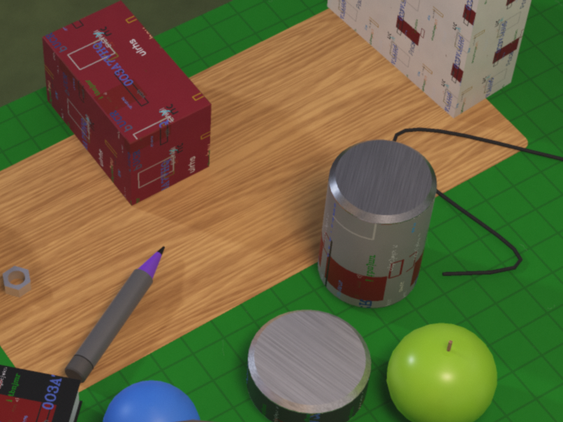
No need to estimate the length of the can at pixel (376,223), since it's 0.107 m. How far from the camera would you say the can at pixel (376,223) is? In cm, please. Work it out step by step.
Physical size ≈ 10.7 cm (as stated)
Edges: (364, 307), (388, 140)
Apparent size = sqrt((388 - 364)^2 + (307 - 140)^2) = 169 px
Focal length ≈ 1700 px
Depth = focal length * physical size / apparent size = 1700 * 10.7 / 169 = 107.6 cm
